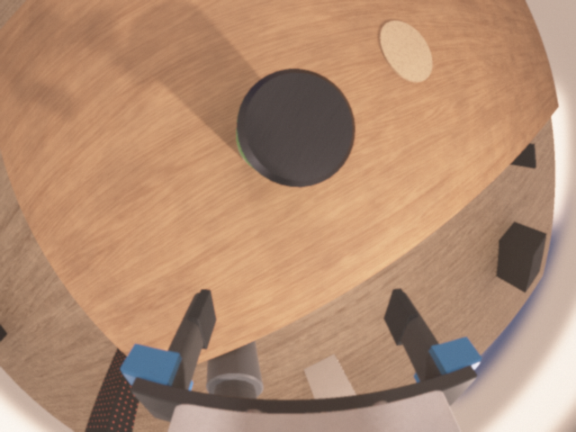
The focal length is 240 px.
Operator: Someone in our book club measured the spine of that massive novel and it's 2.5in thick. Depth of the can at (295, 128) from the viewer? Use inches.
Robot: approx. 4.5in
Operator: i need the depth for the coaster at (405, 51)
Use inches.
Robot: approx. 8.9in
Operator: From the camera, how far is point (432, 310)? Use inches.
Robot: approx. 69.4in
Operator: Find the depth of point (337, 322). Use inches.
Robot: approx. 59.2in
